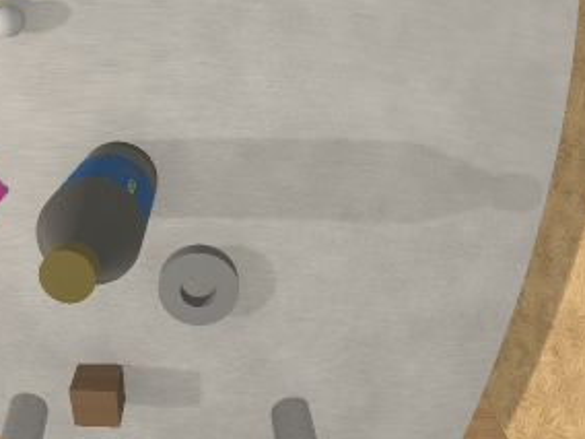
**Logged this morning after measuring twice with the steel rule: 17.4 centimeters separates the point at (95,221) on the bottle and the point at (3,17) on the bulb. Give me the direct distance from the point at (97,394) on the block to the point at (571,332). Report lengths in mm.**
468 mm

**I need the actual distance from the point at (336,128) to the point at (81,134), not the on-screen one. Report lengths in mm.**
182 mm

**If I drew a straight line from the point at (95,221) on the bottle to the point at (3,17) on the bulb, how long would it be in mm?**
174 mm

